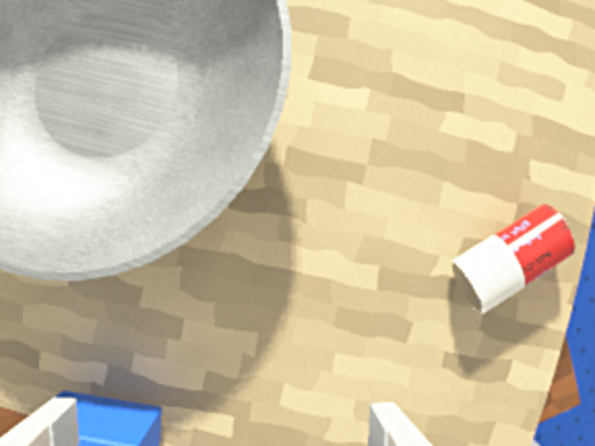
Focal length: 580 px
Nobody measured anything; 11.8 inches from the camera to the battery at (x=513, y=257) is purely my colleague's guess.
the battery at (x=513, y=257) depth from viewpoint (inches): 8.8
